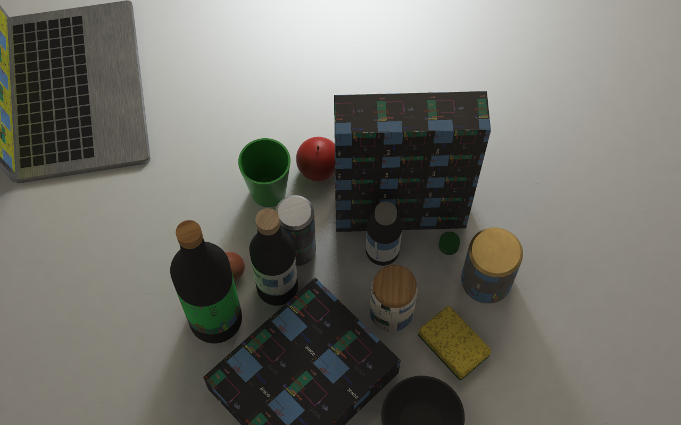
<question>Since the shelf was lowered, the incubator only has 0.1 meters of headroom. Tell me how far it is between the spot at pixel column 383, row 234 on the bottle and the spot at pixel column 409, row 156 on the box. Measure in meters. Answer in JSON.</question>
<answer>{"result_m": 0.14}</answer>
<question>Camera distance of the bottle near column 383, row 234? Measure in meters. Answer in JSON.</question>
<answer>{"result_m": 1.48}</answer>
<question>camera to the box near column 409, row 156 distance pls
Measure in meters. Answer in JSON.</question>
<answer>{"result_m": 1.39}</answer>
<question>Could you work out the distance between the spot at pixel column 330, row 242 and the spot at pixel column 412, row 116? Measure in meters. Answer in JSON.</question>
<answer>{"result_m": 0.32}</answer>
